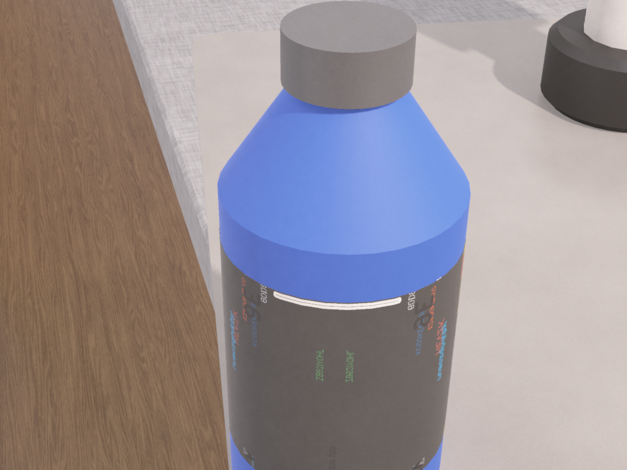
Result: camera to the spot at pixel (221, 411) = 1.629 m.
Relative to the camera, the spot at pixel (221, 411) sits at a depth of 1.629 m.
